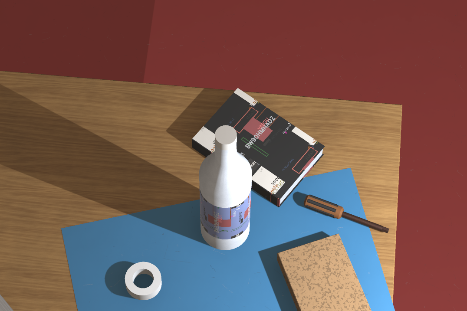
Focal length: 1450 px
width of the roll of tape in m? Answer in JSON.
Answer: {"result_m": 0.05}
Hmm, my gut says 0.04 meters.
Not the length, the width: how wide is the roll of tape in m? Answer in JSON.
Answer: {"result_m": 0.05}
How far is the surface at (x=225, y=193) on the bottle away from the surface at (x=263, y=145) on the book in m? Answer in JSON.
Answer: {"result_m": 0.24}
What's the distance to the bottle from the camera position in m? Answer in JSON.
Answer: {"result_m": 2.06}
